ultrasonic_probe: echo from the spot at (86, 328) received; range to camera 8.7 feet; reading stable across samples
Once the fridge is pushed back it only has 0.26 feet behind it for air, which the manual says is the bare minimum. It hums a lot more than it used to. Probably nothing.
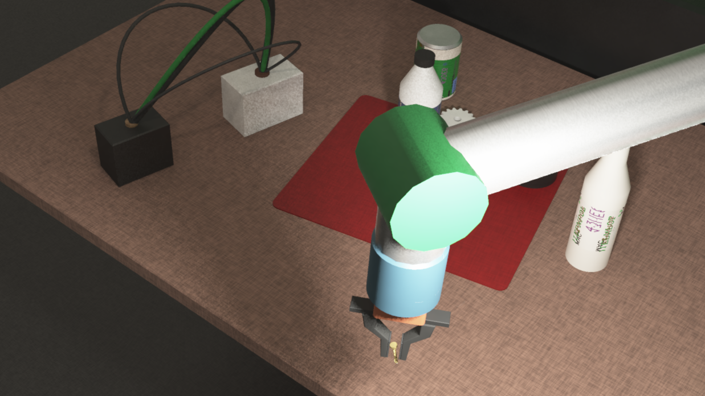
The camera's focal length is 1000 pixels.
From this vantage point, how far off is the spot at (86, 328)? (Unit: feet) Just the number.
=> 8.7
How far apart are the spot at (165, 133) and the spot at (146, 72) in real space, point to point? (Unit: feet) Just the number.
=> 1
